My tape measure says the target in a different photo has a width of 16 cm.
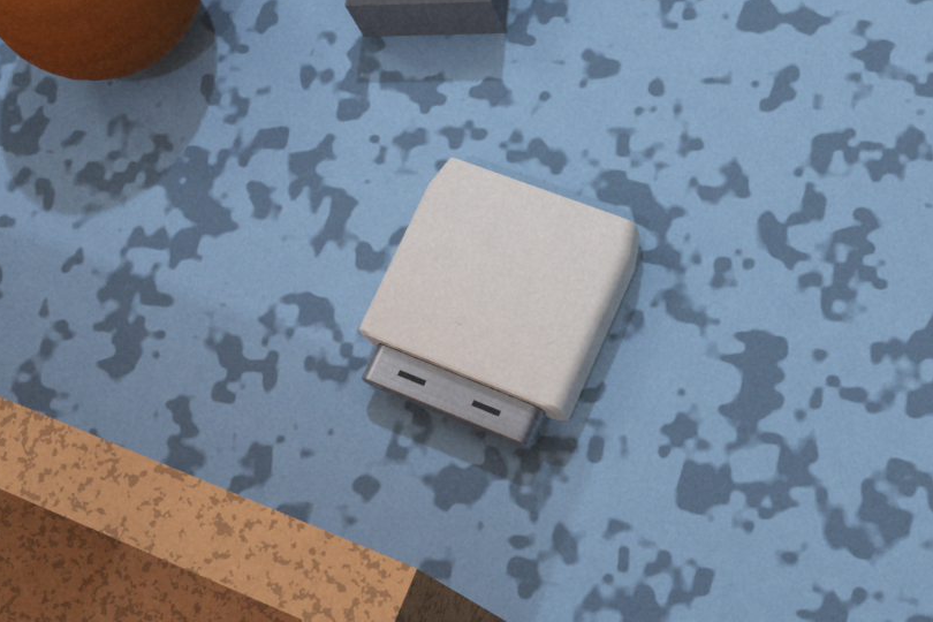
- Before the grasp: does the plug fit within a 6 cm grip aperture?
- yes
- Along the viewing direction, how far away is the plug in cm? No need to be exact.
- Its depth is about 27 cm.
